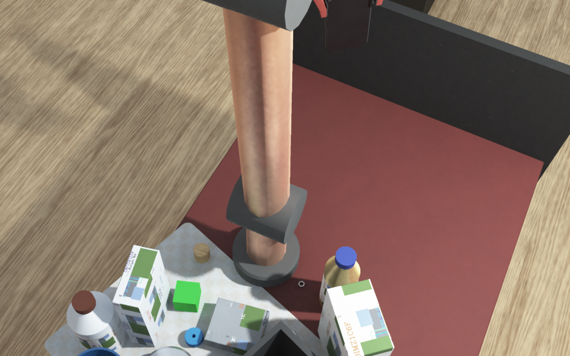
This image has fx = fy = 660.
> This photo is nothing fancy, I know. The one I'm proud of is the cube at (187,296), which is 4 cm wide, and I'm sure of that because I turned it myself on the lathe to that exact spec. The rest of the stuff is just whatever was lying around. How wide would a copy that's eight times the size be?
32 cm.
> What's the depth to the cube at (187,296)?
102.4 cm.
